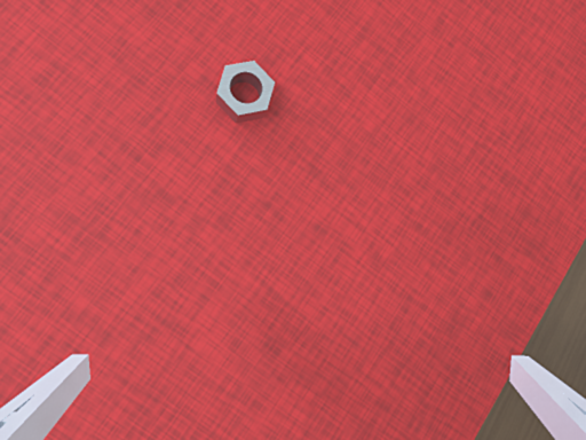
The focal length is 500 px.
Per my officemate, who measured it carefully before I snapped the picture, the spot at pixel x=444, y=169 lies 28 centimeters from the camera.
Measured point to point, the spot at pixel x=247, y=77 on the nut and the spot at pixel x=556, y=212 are 19.1 centimeters apart.
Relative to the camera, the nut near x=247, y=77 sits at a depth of 25.7 centimeters.
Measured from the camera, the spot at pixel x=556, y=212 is 29 centimeters away.
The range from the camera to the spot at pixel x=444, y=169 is 28 centimeters.
